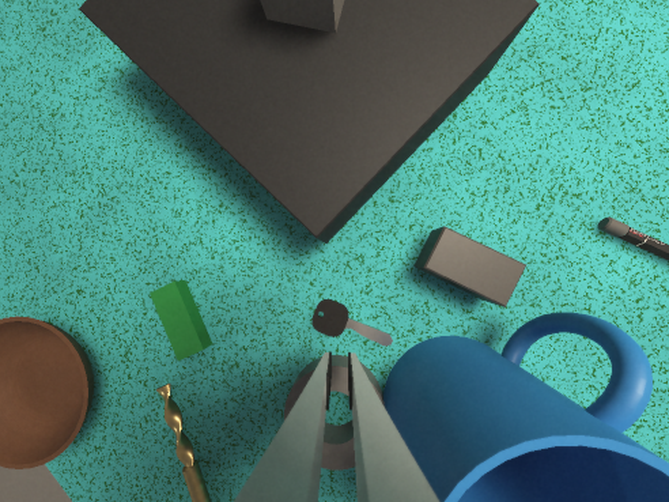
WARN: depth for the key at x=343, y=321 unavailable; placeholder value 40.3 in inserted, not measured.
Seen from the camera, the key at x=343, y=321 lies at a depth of 7 in.
